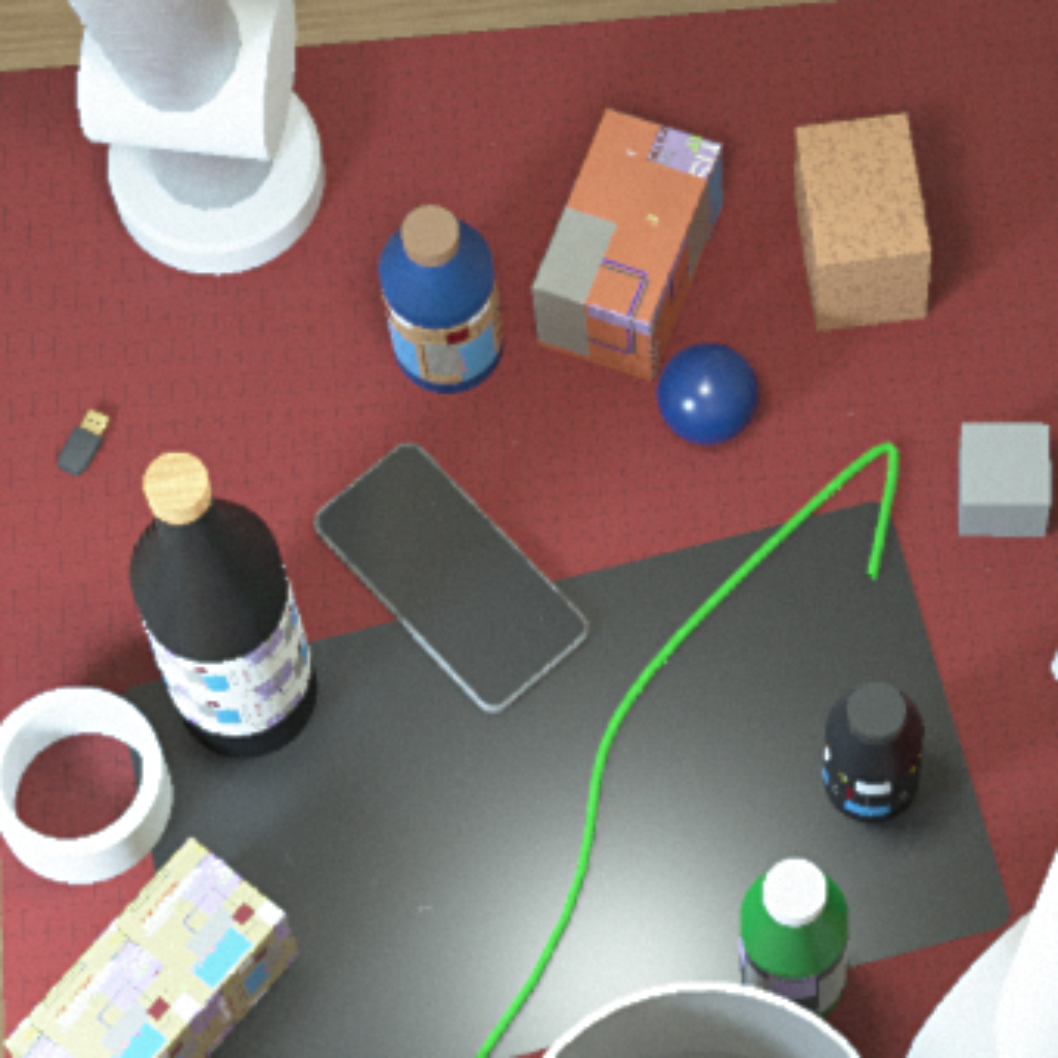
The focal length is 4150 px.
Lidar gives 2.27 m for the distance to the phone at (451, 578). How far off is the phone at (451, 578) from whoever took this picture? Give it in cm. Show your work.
Distance: about 227.0 cm (from the question)
So the depth is 227.0 cm.
